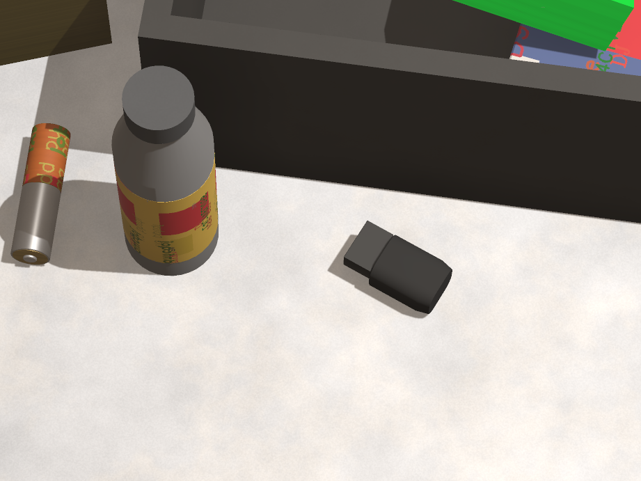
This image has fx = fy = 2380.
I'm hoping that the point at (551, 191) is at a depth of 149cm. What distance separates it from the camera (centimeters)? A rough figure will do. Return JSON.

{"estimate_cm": 110}

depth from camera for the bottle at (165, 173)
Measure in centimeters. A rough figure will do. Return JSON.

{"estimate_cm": 101}

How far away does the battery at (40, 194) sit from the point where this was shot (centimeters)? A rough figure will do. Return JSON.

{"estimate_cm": 110}

